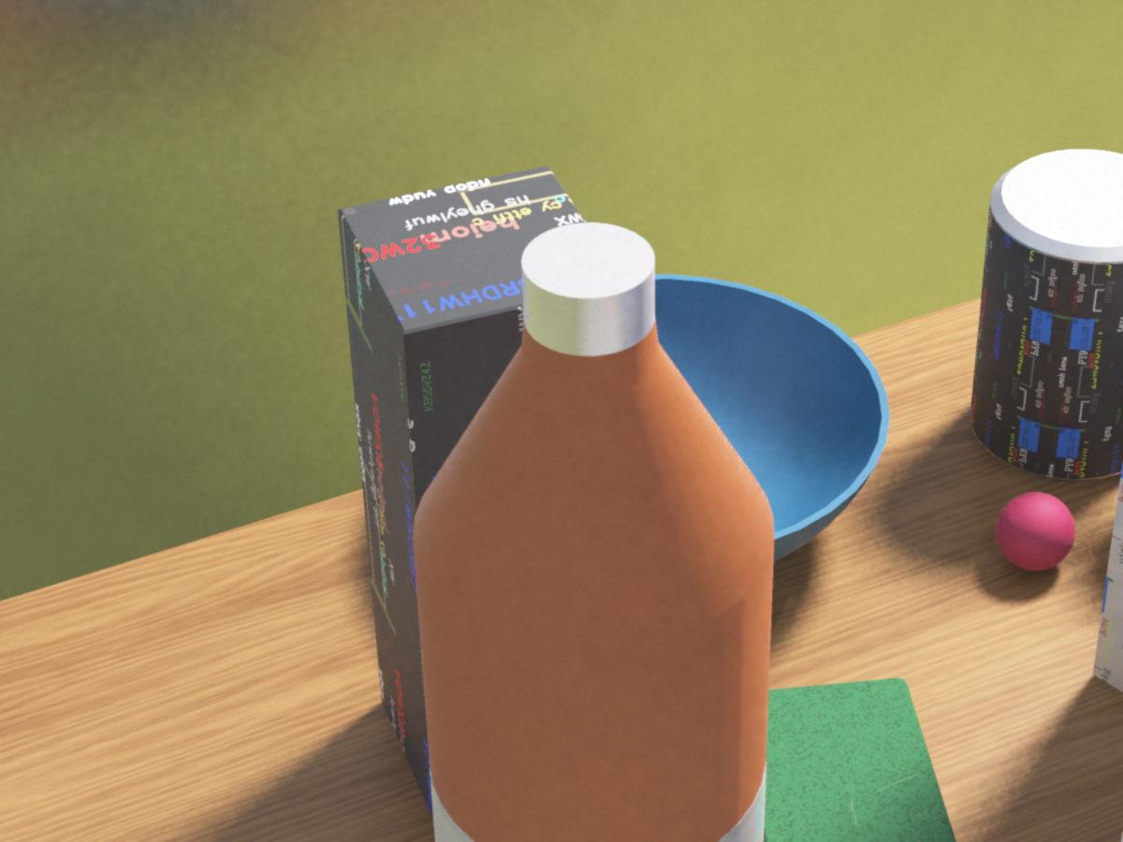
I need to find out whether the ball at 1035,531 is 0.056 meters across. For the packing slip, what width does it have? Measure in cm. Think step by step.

Distance from the camera: about 95.5 cm
Edge pixels: (1007, 503), (1063, 559)
Size in the image = sqrt((1063 - 1007)^2 + (559 - 503)^2) = 79 px
Focal length: about 2600 px
Physical size = distance from the camera * size in the image / focal length = 95.5 * 79 / 2600 = 2.9 cm
